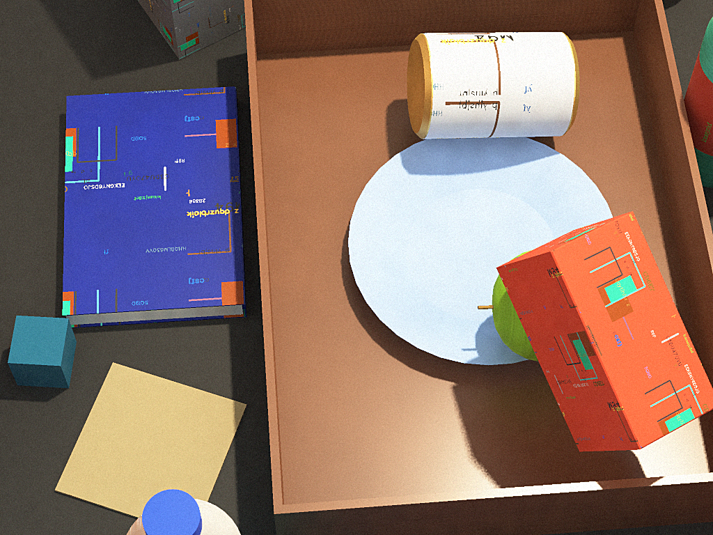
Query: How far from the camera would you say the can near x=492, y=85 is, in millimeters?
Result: Maybe 1103 millimeters.
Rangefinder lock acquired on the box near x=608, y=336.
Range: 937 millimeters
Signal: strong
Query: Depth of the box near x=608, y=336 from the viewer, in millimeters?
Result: It's 937 millimeters.
